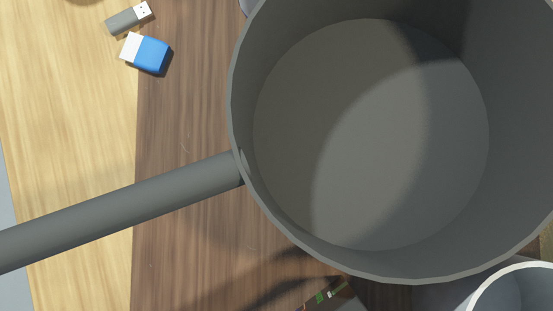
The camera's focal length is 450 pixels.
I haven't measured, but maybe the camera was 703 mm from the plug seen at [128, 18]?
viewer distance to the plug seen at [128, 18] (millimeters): 366
